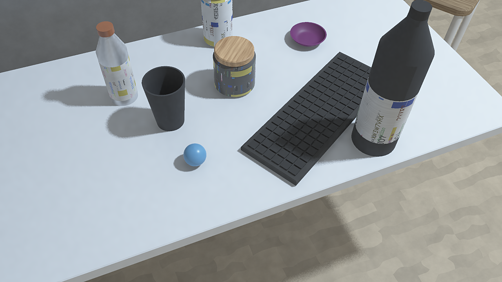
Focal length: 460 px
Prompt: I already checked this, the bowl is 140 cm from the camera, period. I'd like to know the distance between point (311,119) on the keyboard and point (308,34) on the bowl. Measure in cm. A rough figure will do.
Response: Around 36 cm

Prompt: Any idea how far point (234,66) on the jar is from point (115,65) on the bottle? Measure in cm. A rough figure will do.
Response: Around 29 cm

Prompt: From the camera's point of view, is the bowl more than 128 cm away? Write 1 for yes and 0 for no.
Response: 1

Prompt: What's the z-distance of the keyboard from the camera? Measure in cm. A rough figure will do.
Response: Around 116 cm

